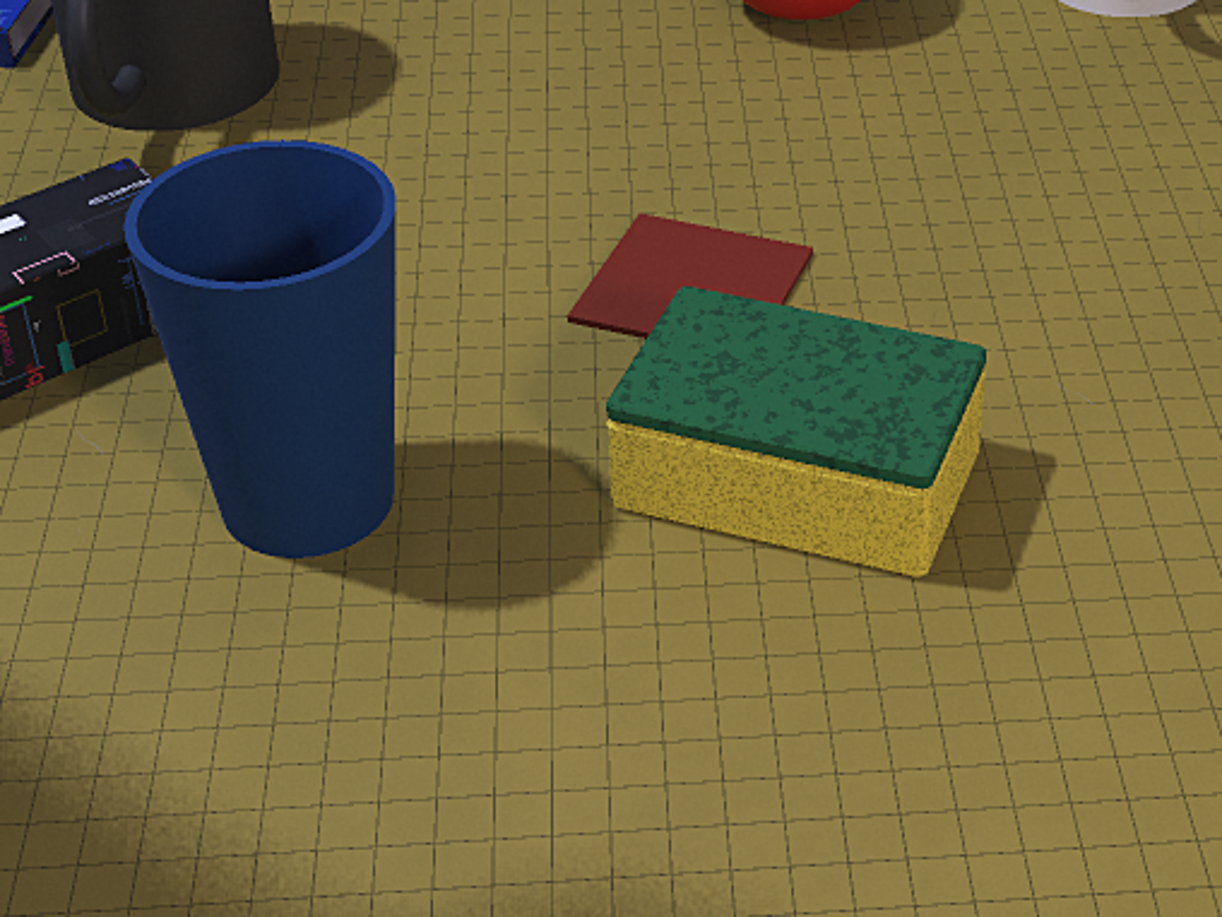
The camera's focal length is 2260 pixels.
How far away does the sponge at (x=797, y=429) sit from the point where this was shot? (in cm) About 59.7 cm from the camera.
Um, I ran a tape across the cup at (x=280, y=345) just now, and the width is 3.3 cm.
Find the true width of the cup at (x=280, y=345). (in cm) You said it's 3.3 cm.
